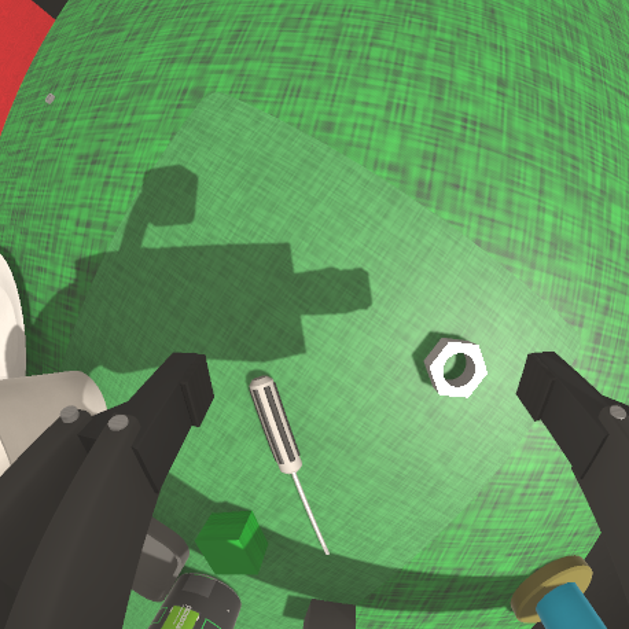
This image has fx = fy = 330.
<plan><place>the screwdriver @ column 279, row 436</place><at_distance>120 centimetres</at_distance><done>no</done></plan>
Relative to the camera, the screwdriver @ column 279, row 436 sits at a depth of 19.6 centimetres.
